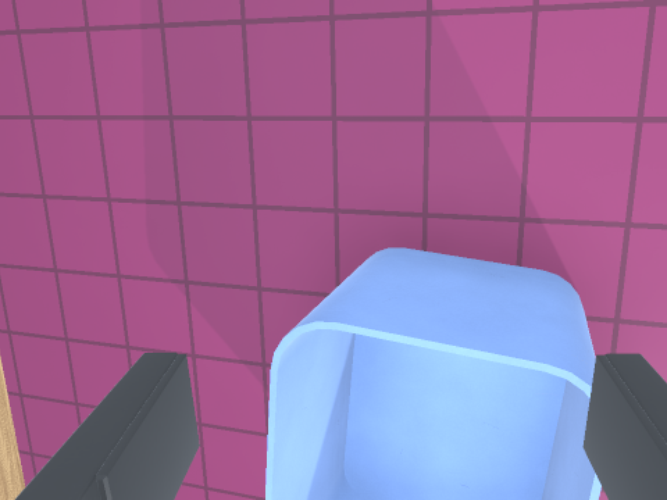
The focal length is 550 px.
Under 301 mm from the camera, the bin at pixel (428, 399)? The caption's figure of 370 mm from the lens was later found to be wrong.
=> yes
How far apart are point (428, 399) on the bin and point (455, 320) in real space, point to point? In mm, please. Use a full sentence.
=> Going straight from point (428, 399) on the bin to point (455, 320) covers 97 mm.
